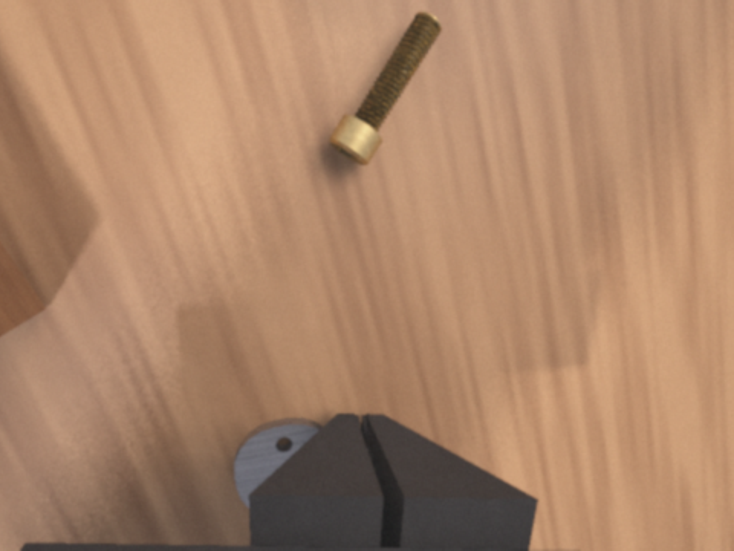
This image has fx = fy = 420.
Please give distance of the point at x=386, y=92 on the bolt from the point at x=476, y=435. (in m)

0.086 m

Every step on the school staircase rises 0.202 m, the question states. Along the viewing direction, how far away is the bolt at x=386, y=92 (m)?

0.081 m

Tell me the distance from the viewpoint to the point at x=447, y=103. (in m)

0.092 m

